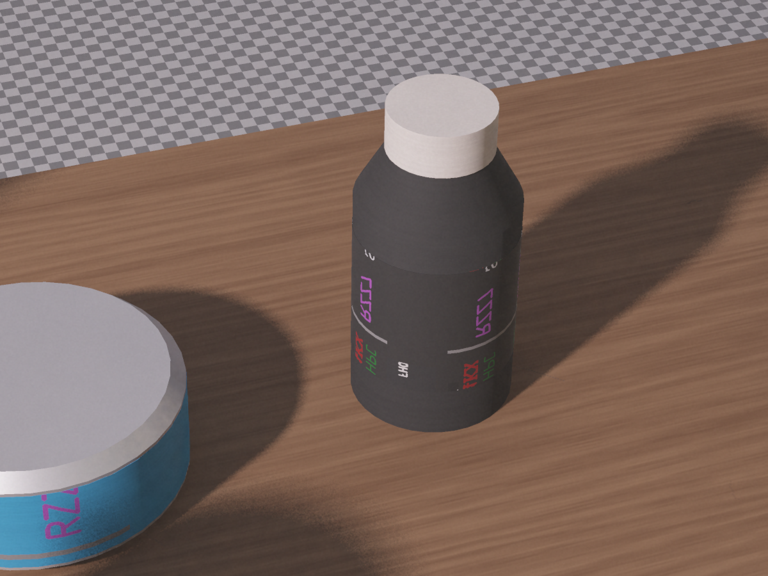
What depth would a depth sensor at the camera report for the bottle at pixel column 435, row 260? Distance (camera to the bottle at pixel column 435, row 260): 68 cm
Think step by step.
Depth ≈ 68.0 cm (from the question)
No estimate is needed, so the answer is 68.0 cm.
